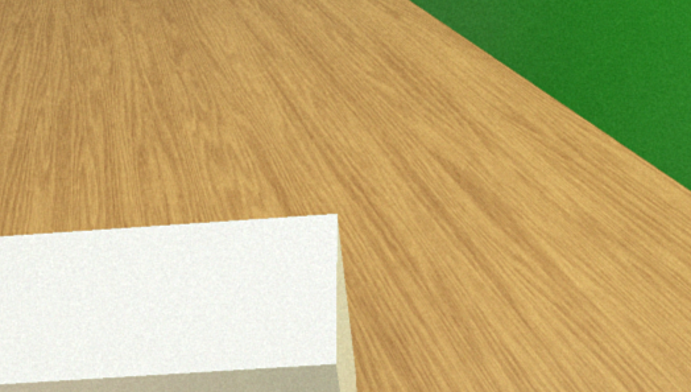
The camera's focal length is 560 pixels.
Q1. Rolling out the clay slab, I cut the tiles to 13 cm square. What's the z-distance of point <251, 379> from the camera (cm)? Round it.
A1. Approximately 12 cm

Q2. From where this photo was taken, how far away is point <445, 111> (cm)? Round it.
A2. Approximately 35 cm

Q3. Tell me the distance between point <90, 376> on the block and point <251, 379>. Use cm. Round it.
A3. Approximately 3 cm

